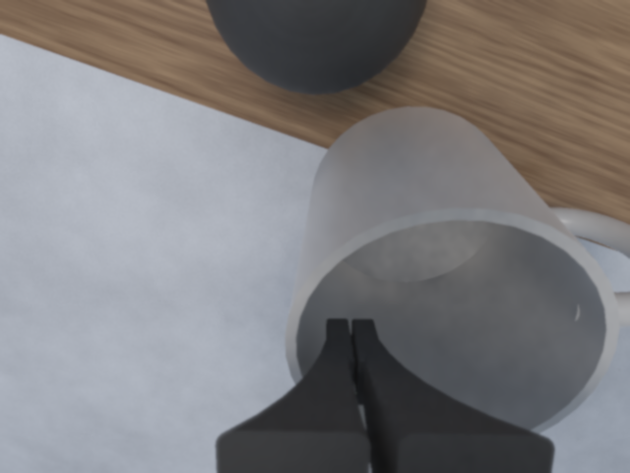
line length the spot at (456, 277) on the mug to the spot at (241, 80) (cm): 13
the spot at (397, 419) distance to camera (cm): 8
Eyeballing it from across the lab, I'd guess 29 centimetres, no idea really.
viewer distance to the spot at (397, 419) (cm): 8
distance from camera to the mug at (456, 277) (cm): 21
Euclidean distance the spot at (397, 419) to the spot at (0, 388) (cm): 30
